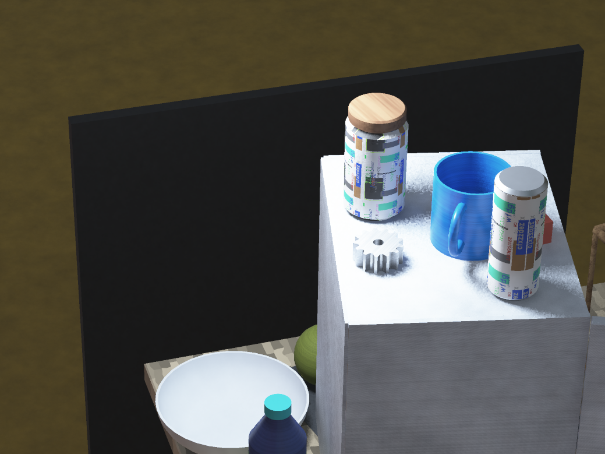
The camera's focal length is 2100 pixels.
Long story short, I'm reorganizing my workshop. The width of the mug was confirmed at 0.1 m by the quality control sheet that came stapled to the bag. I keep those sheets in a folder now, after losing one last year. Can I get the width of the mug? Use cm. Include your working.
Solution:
True size = 10.0 cm (your figure)
So the width is 10.0 cm.
